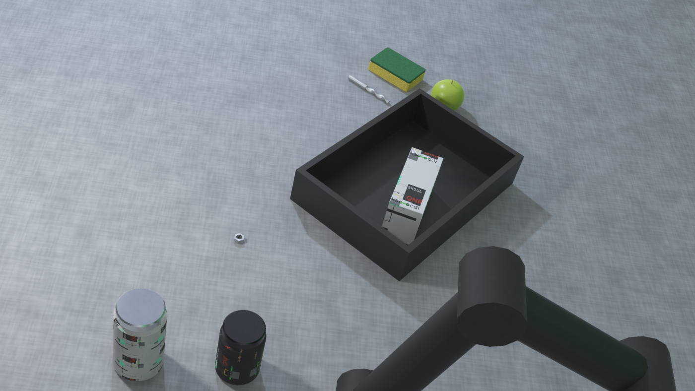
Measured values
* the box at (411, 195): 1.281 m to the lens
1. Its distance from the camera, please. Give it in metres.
1.281 m.
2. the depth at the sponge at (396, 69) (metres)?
Approximately 1.56 m.
